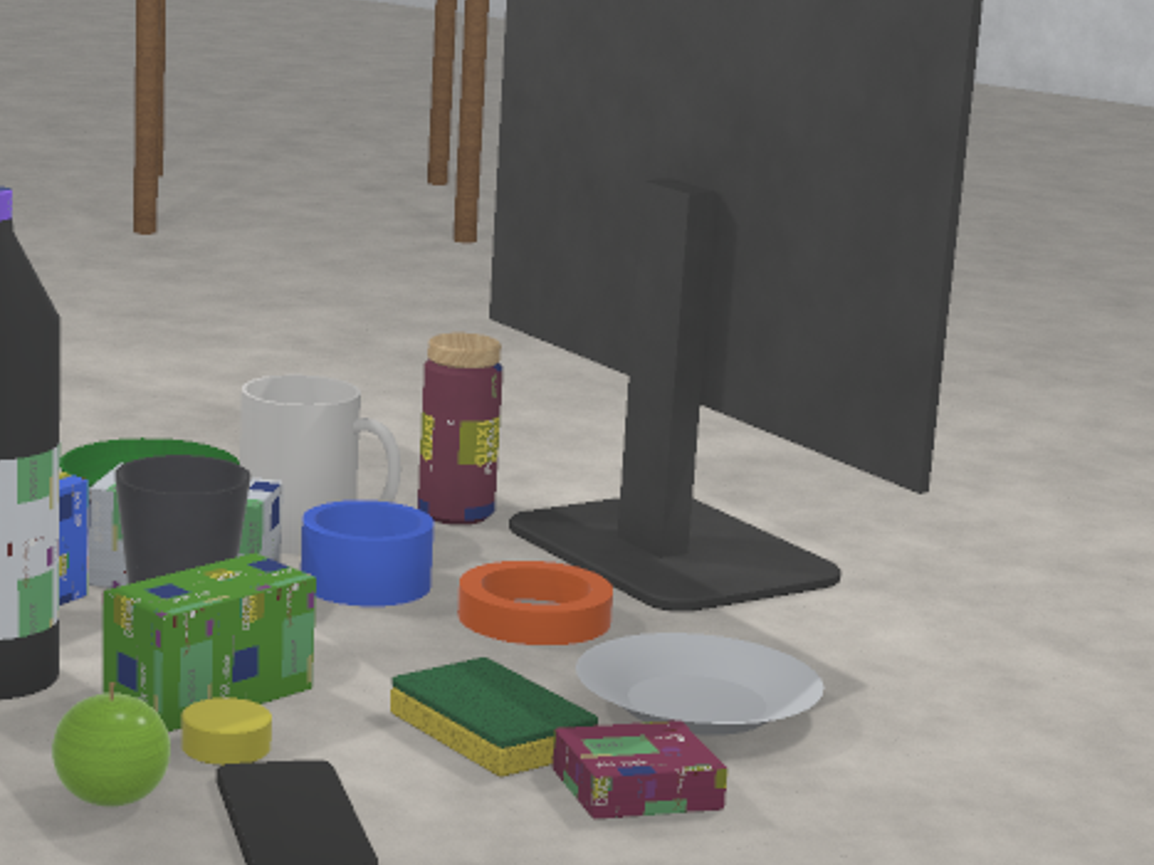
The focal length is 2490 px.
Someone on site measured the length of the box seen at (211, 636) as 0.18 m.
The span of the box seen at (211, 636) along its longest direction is 0.18 m.
